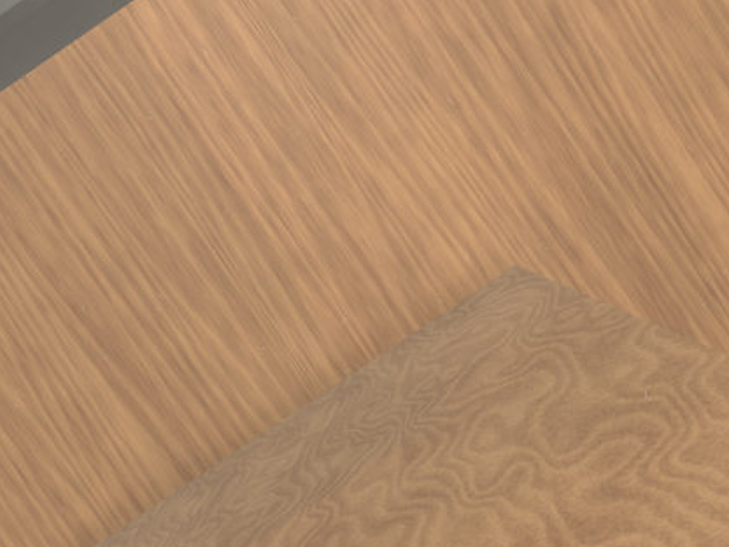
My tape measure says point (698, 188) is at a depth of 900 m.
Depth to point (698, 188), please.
It looks closer to 900 millimetres, so I'd double-check that 900 m.
